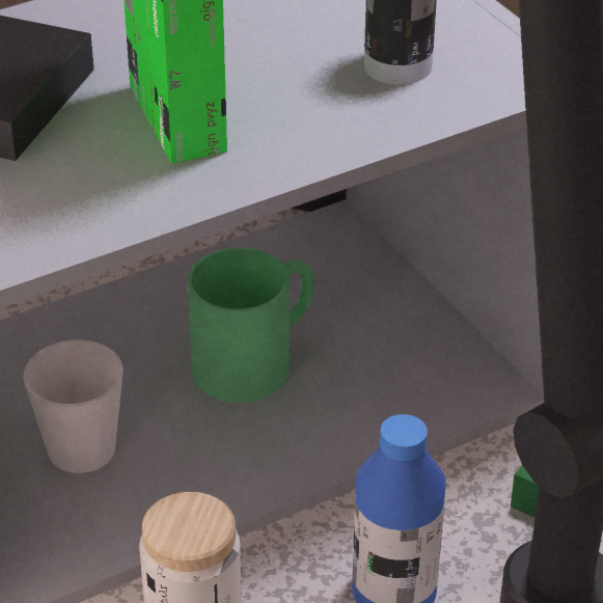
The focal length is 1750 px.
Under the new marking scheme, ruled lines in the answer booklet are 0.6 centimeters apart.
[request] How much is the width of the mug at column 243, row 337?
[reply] 8 centimeters.
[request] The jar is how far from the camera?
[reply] 113.4 centimeters.
